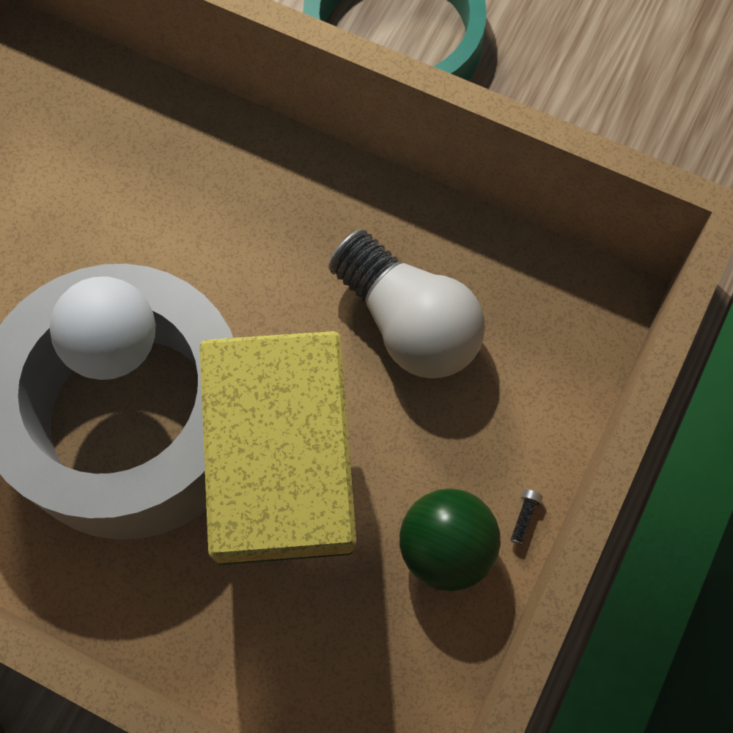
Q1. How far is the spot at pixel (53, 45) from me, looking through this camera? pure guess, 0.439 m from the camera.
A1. 0.576 m

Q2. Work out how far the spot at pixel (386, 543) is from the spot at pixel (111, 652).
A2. 0.128 m

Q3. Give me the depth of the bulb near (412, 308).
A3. 0.476 m

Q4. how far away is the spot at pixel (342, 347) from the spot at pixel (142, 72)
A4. 0.185 m

